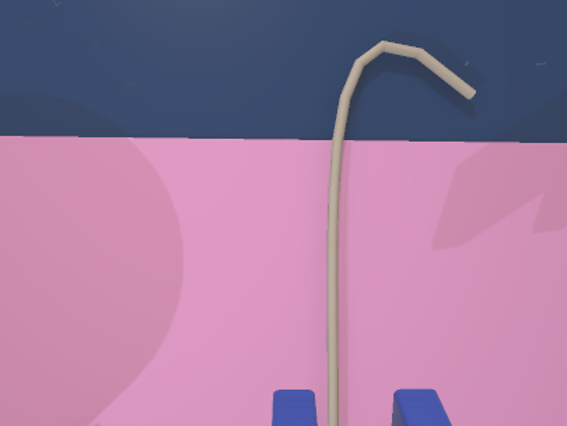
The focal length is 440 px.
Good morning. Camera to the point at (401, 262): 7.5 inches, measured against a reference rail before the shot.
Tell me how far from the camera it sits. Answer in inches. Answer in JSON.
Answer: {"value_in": 7.5}
